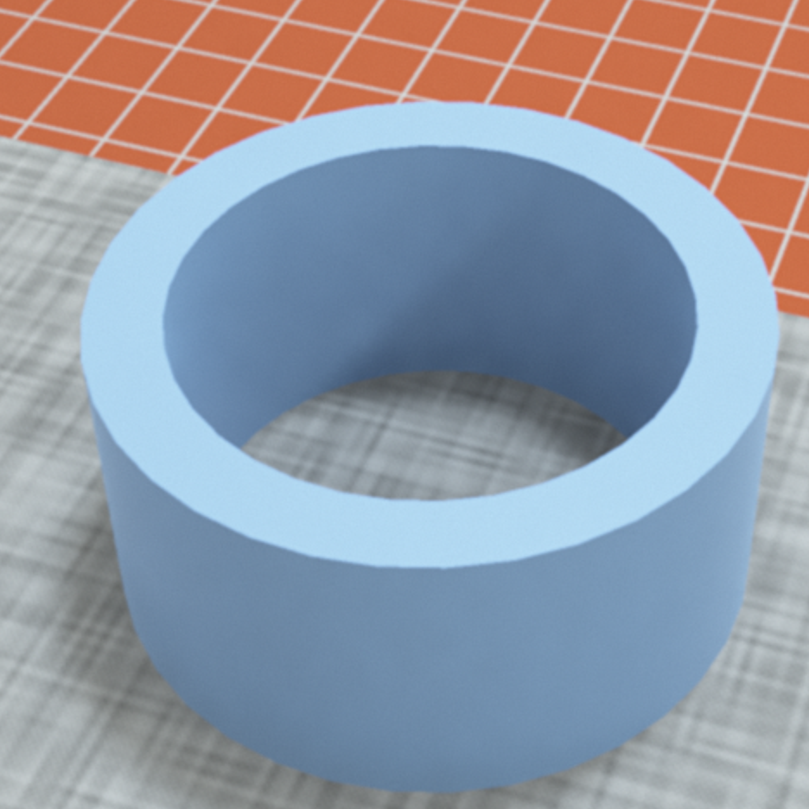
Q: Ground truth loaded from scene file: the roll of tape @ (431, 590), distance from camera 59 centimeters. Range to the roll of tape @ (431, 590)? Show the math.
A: Distance from the camera ≈ 59.0 cm (from the question)
So the depth is 59.0 cm.
